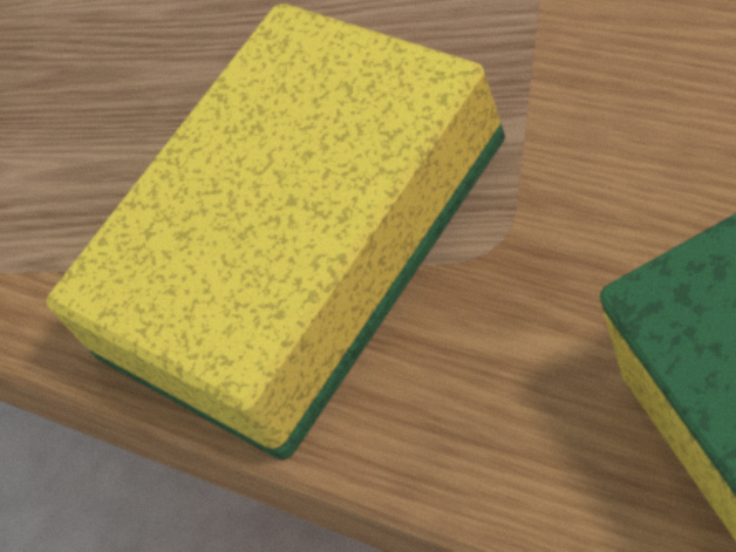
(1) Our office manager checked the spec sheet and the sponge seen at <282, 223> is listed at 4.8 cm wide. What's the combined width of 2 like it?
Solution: 9.6 cm
